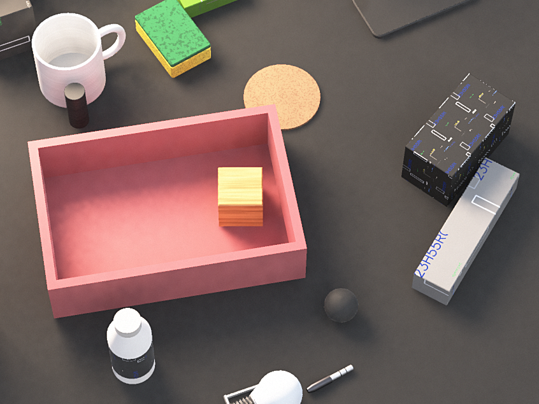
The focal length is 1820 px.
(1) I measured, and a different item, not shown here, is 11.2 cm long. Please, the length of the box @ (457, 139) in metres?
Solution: 0.15 m
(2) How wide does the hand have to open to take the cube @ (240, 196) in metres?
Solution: 0.05 m
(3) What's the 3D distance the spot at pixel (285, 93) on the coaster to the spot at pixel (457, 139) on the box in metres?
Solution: 0.24 m
